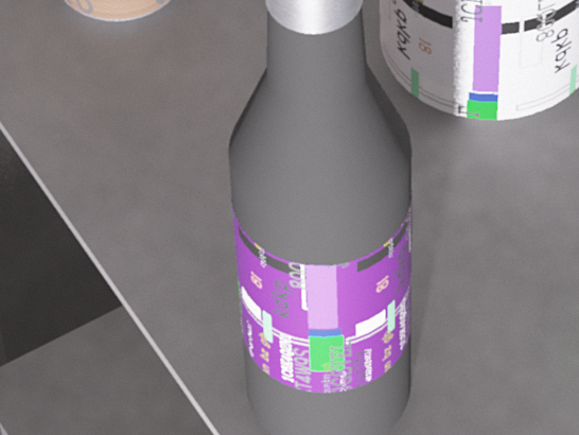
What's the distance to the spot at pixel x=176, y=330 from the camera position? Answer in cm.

107 cm

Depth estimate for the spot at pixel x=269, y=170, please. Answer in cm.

92 cm

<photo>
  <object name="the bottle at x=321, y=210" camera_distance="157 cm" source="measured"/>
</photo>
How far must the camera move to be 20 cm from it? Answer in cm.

137 cm

